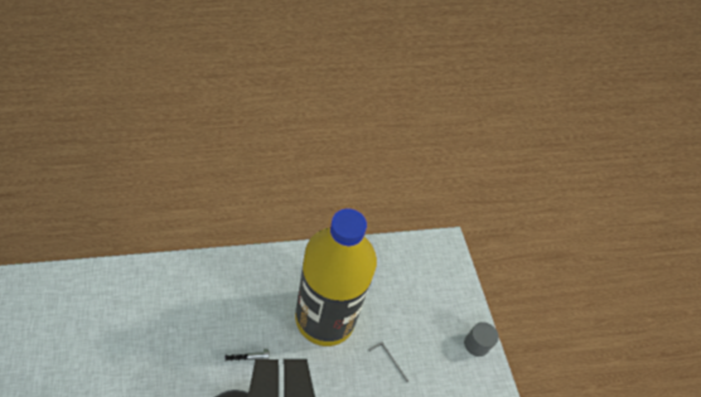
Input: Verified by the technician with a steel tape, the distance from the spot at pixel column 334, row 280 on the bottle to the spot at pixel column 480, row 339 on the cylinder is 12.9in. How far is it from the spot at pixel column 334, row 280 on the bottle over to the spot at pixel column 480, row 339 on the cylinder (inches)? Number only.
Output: 12.9
